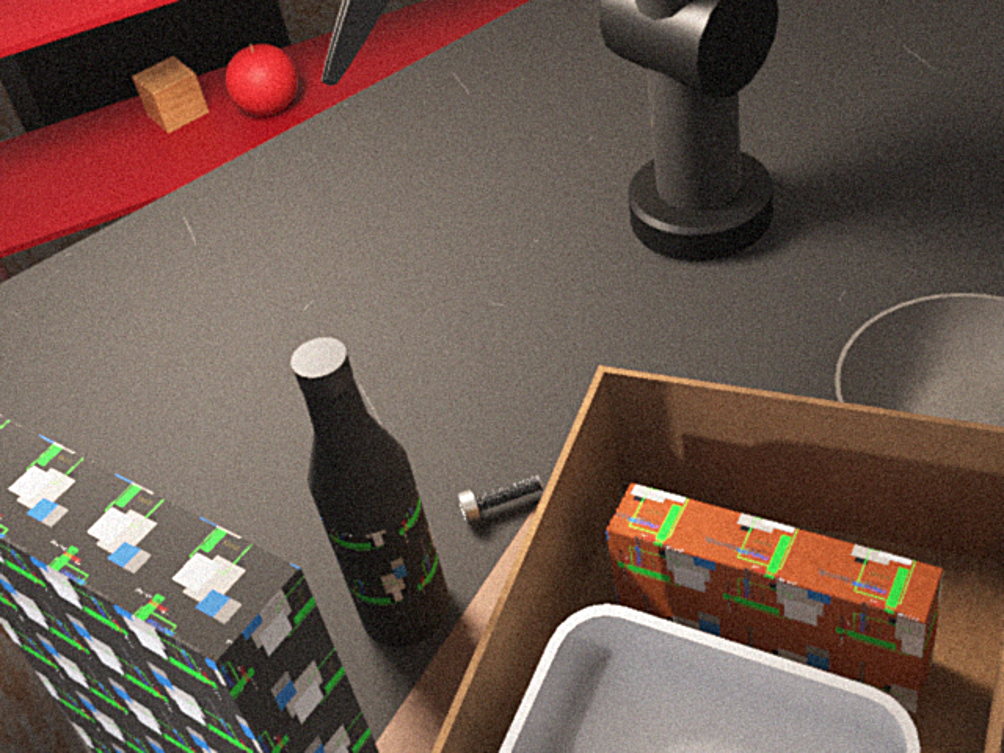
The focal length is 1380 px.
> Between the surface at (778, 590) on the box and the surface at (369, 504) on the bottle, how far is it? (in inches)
9.2
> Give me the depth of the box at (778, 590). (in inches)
30
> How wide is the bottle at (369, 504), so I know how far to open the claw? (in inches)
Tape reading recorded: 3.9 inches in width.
3.9
